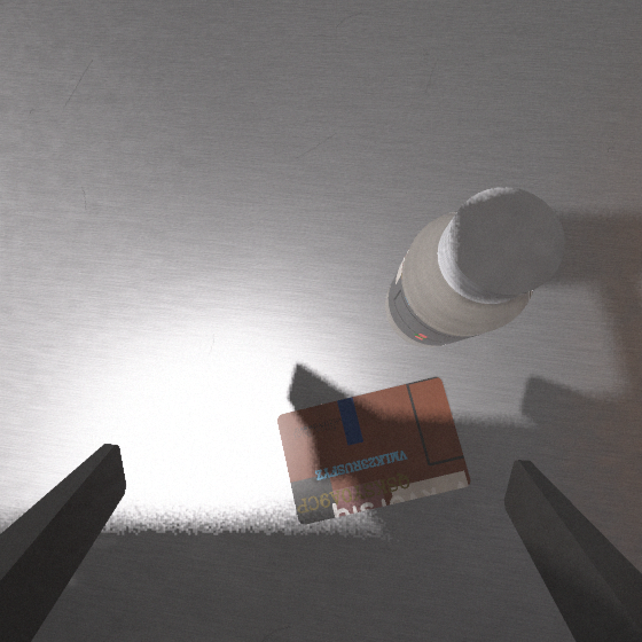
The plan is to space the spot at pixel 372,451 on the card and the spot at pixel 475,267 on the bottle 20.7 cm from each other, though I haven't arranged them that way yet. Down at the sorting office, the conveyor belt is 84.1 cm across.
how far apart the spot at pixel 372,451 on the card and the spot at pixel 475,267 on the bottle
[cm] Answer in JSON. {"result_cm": 11.8}
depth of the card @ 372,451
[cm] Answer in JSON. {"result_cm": 18.5}
